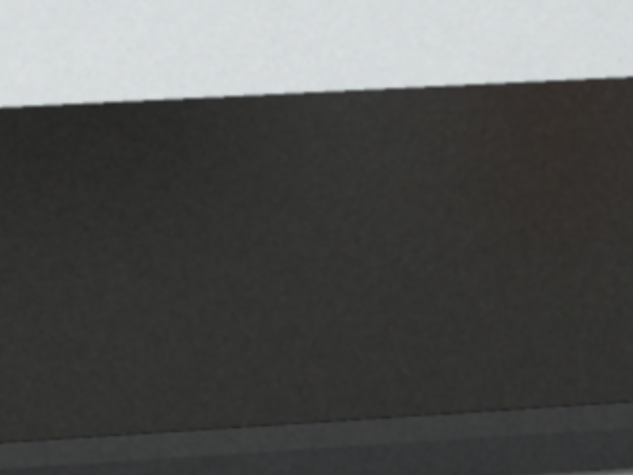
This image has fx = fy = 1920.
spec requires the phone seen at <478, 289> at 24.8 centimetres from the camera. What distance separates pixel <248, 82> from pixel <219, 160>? Looks like 3.5 centimetres.
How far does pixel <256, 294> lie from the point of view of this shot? Looks like 20.3 centimetres.
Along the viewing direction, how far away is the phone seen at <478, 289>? Close to 20.2 centimetres.
